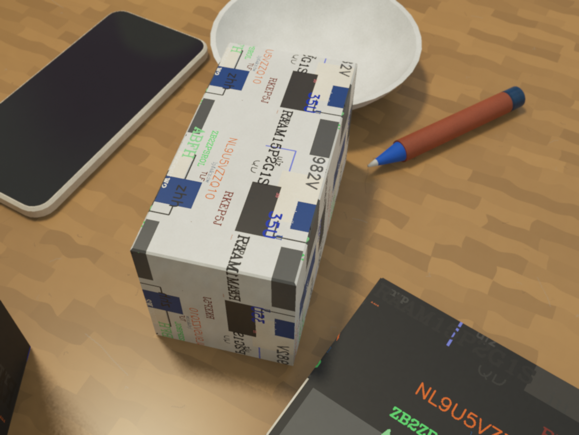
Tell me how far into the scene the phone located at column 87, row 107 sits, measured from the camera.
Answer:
37.7 cm
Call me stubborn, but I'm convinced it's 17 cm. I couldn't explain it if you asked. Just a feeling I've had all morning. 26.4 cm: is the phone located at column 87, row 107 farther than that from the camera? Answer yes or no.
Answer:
yes
